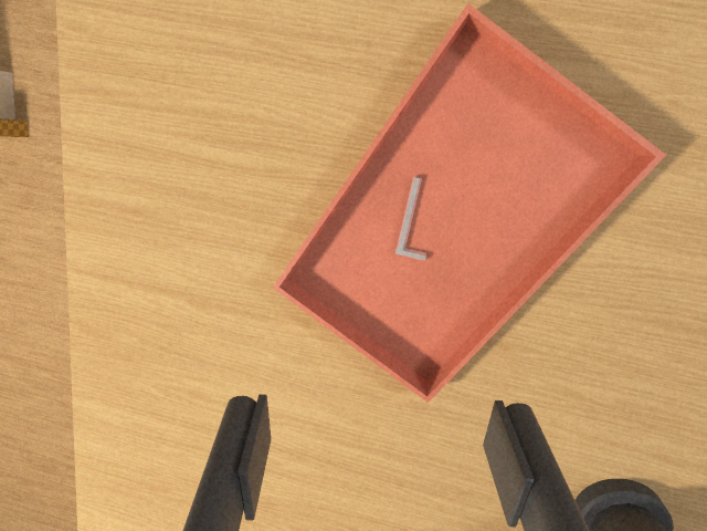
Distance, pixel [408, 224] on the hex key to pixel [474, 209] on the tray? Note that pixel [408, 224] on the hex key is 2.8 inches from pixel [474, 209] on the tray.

2.8 inches

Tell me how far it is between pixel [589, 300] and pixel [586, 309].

approximately 0.4 inches

